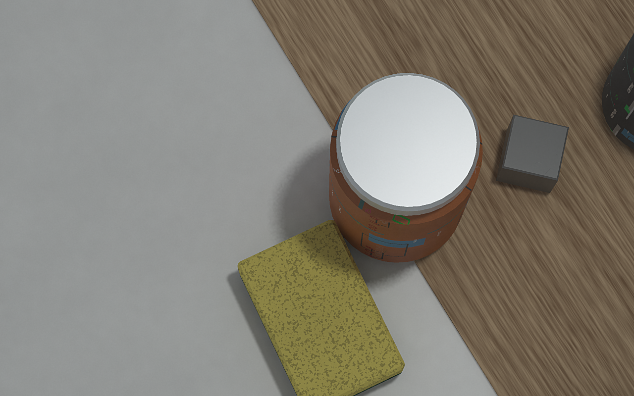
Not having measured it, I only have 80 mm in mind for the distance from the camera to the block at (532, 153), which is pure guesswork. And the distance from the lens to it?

922 mm

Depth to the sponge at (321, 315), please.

909 mm

